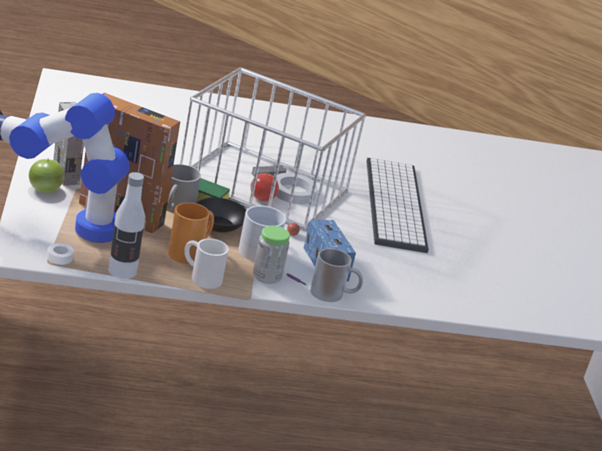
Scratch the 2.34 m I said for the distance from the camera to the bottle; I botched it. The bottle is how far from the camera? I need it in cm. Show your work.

Real size ≈ 5.8 cm
Opposite edges: (115, 223), (143, 227)
Size in the image = √((143 - 115)² + (227 - 223)²) = 28 px
Focal length ≈ 1250 px
Depth = focal length × real size / size in the image = 1250 × 5.8 / 28 = 258.9 cm
